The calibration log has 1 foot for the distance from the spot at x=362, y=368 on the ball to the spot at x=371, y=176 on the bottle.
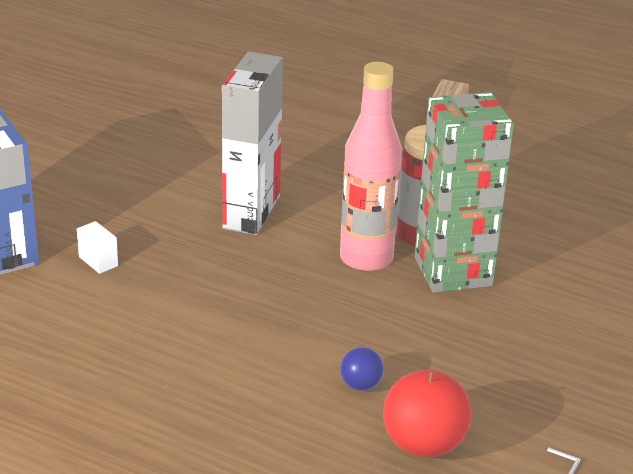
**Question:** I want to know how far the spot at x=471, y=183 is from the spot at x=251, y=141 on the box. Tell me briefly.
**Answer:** Straight line: 1.1 feet.

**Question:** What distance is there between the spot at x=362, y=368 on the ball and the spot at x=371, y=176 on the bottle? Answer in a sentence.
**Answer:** It comes to 1 foot.

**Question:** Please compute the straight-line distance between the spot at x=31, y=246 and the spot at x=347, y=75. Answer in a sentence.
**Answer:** I get 2.6 feet.

